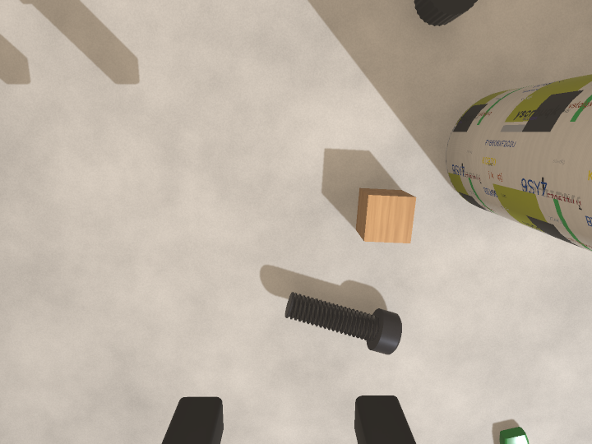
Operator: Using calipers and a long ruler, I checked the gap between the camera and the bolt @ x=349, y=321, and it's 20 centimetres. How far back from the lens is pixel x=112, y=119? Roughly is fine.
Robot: 19 centimetres
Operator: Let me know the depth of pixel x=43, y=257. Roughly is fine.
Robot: 20 centimetres
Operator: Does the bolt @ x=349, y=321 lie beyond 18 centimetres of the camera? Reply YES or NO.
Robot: YES
